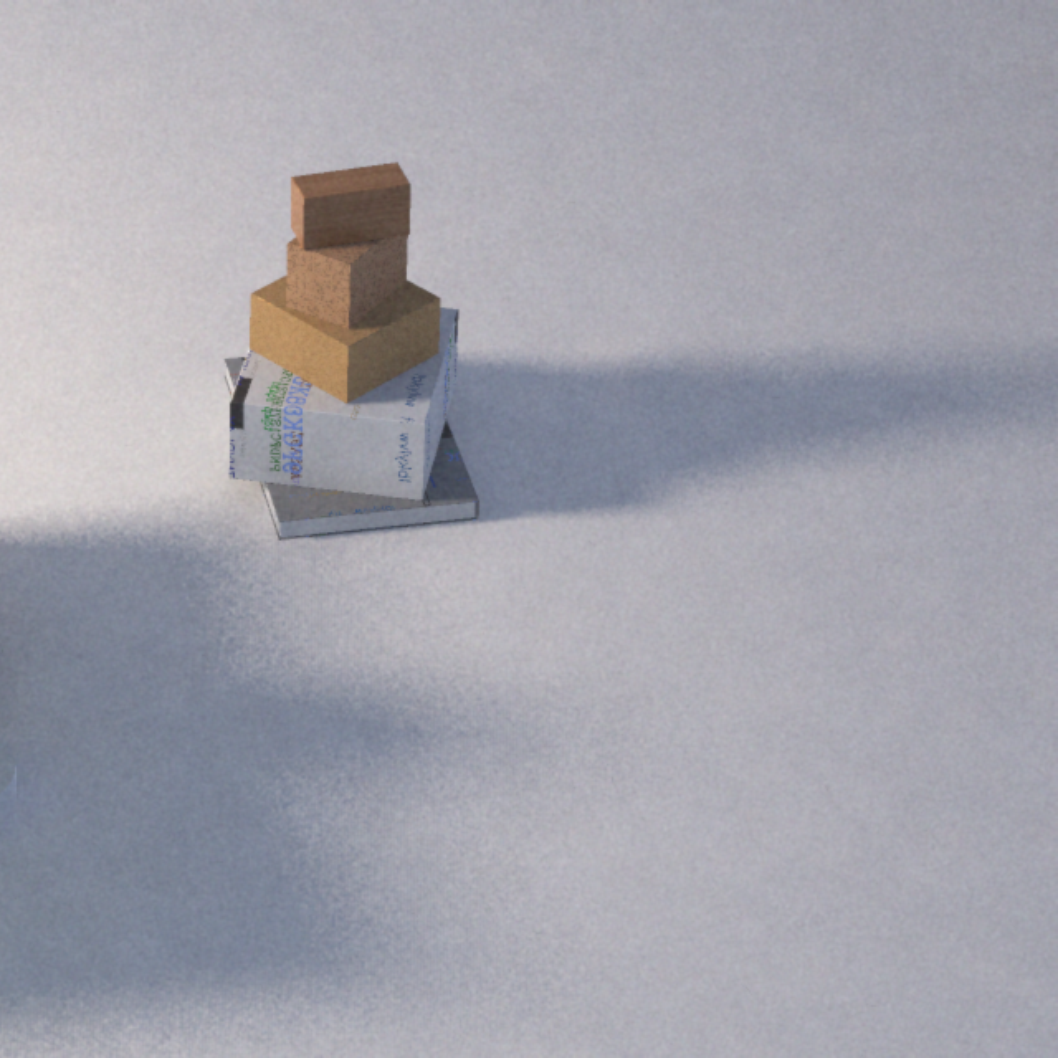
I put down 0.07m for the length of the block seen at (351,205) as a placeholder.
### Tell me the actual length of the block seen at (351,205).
Roughly 0.09m

